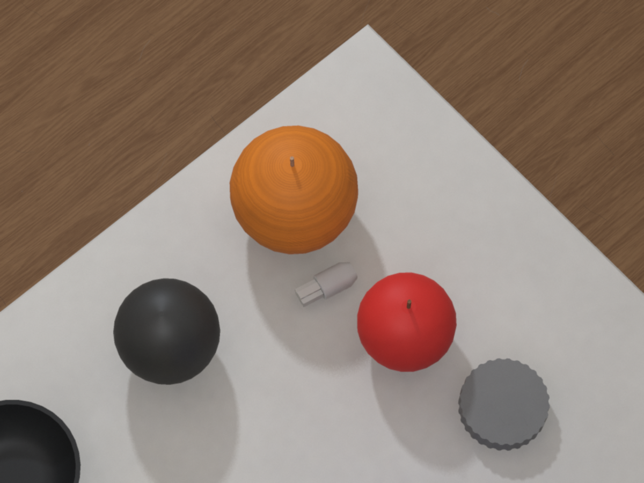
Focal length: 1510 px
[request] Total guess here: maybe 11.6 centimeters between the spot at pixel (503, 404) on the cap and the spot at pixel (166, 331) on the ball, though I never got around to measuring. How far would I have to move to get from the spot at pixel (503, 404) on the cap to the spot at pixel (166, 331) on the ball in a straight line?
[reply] 21.6 centimeters
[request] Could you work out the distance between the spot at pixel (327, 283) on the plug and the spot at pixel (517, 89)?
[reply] 95.6 centimeters
